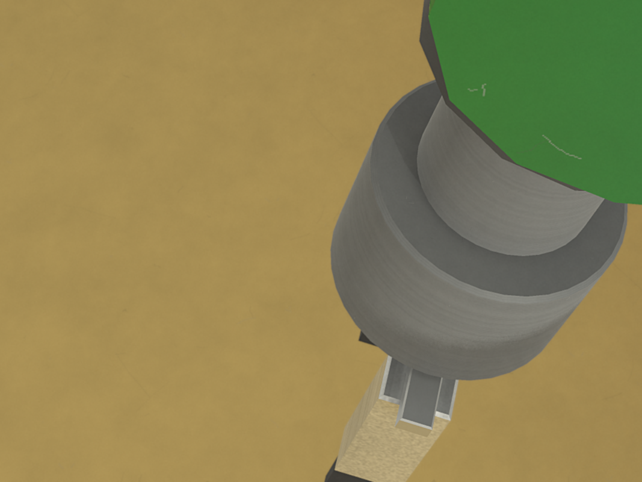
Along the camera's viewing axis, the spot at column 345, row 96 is 68.1 in out.
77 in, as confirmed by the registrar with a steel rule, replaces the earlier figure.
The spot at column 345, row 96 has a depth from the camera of 77 in.
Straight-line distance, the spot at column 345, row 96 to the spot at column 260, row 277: 11.8 in.
